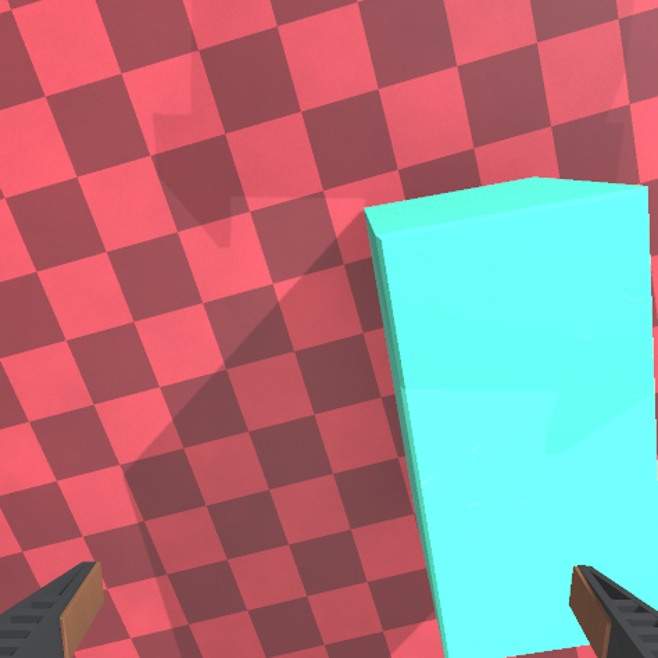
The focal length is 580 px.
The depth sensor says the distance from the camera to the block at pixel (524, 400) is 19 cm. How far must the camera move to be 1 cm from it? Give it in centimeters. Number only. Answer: 18
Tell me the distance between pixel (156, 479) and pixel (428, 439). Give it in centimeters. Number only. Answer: 19
